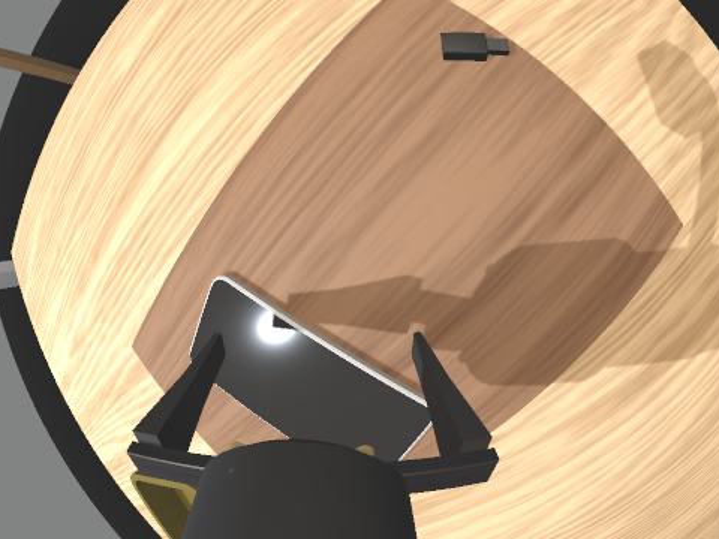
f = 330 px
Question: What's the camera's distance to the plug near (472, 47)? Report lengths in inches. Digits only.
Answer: 5.2

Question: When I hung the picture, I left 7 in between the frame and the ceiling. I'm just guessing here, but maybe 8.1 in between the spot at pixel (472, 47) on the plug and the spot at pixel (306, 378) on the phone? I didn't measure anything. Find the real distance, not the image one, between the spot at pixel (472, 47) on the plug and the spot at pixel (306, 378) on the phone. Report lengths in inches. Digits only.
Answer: 7.9

